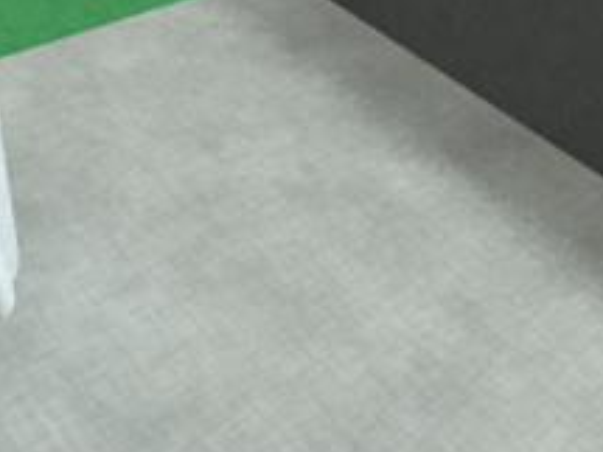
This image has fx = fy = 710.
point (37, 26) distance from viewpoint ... 176 cm.
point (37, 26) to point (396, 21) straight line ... 143 cm.
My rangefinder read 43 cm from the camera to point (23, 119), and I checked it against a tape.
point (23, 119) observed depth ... 43 cm.
